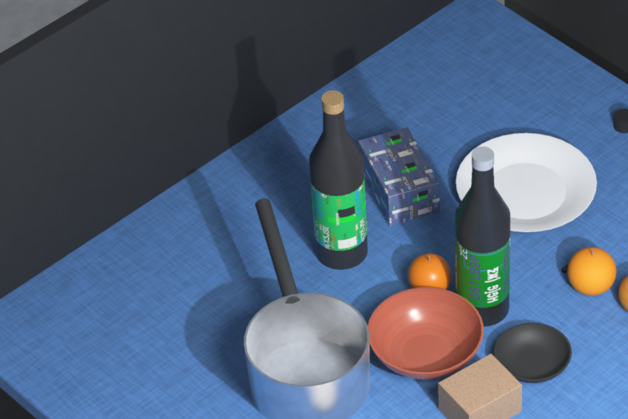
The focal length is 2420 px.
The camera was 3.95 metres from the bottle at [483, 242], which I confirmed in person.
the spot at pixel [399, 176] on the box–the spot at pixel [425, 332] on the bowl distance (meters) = 0.32
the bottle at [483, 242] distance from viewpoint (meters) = 3.95
